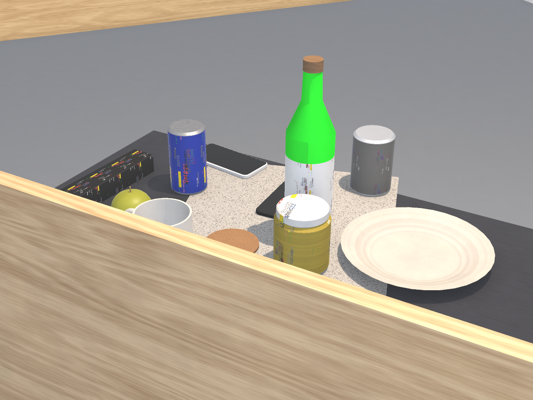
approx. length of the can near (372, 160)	12.6 centimeters
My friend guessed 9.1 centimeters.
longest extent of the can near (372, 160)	12.6 centimeters
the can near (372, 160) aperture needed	7.2 centimeters
